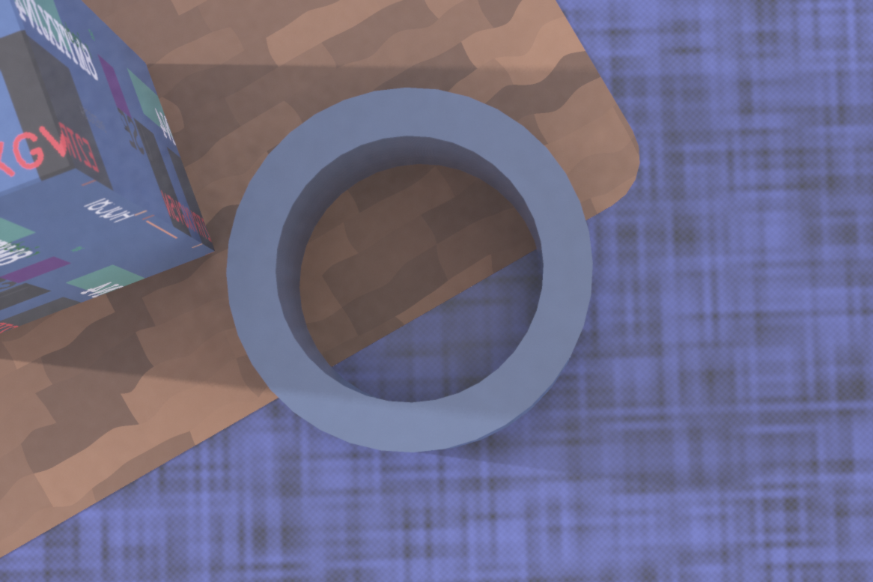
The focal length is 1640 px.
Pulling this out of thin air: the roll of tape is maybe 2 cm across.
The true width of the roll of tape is 10 cm.
